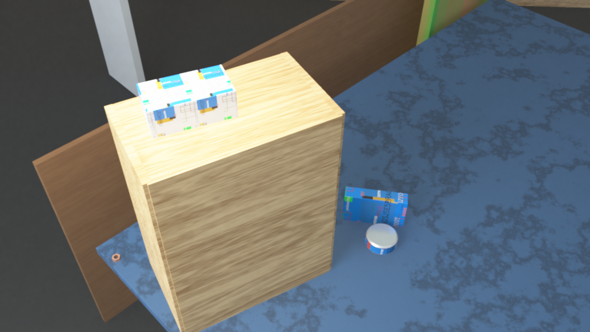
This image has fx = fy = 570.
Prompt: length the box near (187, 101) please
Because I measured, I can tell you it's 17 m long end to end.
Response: I think there's been a mix-up: it looks like 17.1 cm, not 17 m.

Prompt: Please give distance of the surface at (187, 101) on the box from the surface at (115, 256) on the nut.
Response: 65 cm

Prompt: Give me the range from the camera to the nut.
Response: 149.4 cm

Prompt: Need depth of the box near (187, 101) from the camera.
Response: 102.7 cm

